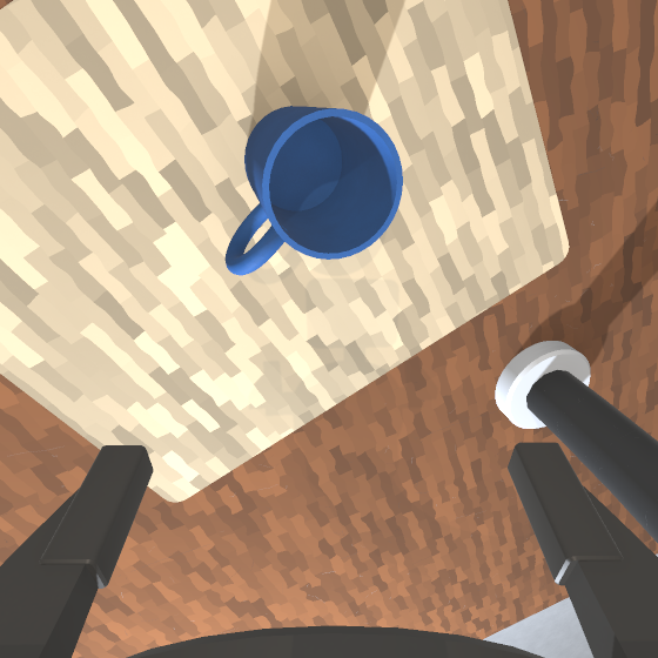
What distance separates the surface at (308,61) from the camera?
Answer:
25.9 centimetres
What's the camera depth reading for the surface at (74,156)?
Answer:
25.1 centimetres
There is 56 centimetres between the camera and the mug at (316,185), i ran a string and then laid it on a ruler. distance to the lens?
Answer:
56 centimetres
